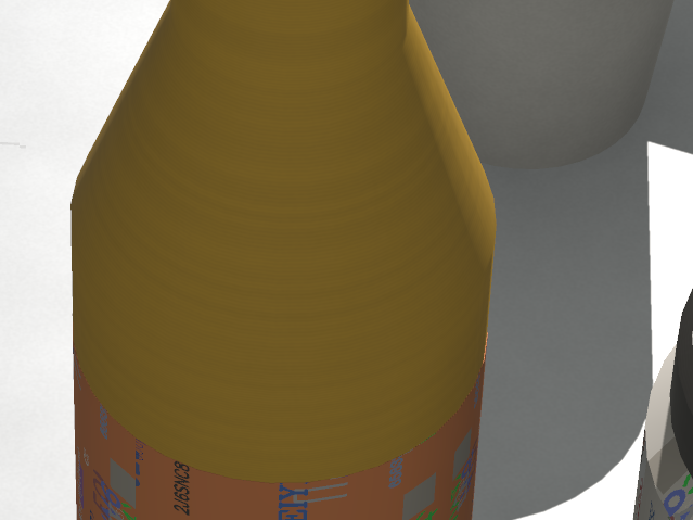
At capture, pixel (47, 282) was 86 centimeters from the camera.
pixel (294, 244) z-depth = 63.2 centimeters
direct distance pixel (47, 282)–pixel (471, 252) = 22.2 centimeters
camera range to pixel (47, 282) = 86 centimeters
